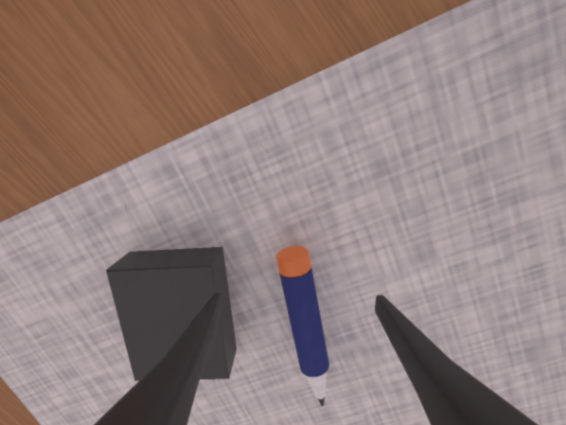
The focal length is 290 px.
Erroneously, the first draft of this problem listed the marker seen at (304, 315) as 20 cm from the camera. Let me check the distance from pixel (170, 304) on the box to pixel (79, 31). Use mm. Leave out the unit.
141

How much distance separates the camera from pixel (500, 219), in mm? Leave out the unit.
154

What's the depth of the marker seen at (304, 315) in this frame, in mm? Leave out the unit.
154

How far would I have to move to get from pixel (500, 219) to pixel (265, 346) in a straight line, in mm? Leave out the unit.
153

